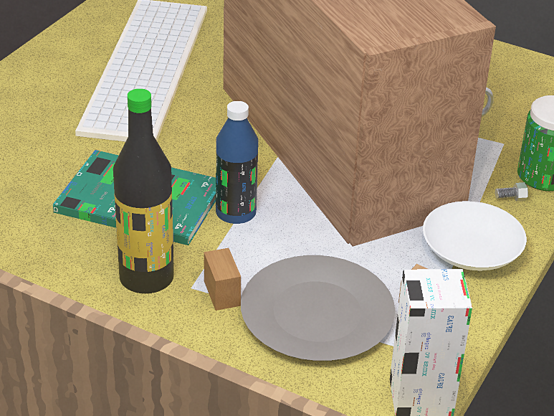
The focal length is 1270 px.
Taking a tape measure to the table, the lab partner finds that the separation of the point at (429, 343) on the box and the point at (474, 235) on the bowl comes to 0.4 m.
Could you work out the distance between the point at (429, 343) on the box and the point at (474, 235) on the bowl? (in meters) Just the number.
0.4
